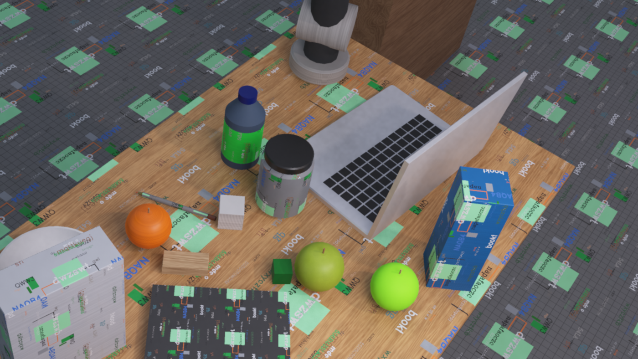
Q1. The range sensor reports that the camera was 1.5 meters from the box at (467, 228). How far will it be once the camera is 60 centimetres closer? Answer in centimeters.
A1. That would be 90 centimetres.

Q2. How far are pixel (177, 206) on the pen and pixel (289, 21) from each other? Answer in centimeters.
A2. Straight line: 216.3 centimetres.

